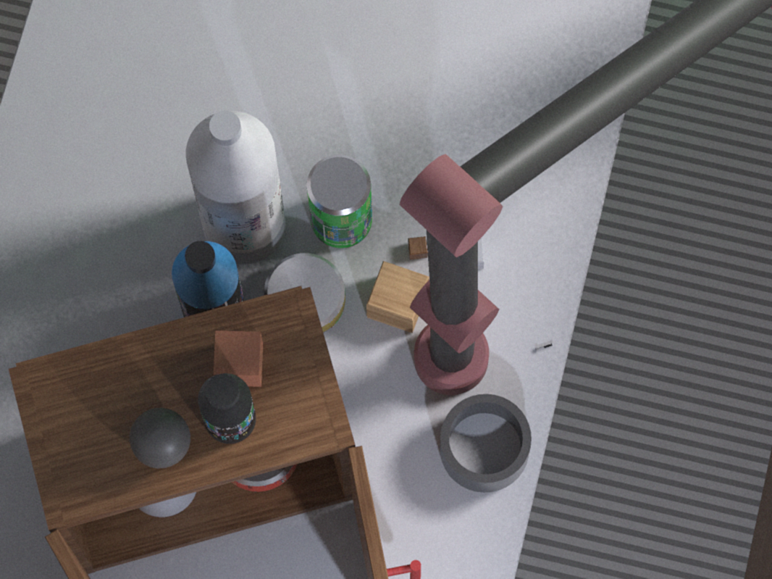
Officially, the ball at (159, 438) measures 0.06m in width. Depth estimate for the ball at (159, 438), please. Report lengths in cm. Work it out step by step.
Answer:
True size = 6.0 cm (from the question)
Opposite edges: (129, 438), (190, 438)
Size in pixels = 190 - 129 = 61 px
Focal length ≈ 2580 px
Distance = focal length * true size / size in pixels = 2580 * 6.0 / 61 = 253.8 cm
